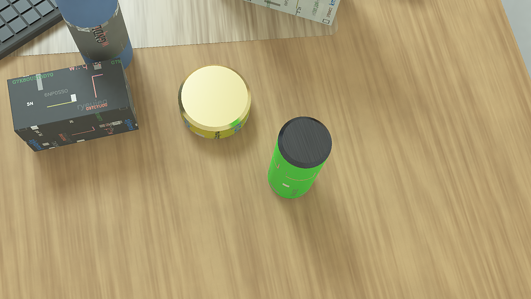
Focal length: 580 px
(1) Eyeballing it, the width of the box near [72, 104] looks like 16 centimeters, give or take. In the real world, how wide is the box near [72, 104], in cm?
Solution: About 12.4 centimeters.
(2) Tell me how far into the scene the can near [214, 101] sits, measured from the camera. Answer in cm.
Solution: About 67.1 centimeters.
